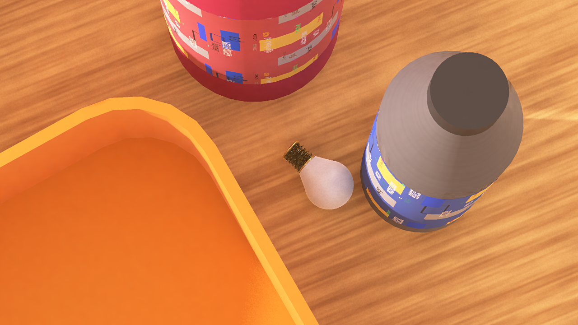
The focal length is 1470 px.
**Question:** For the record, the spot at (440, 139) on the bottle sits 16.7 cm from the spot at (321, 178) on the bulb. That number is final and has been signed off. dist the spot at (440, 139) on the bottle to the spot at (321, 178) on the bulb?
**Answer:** 16.7 cm

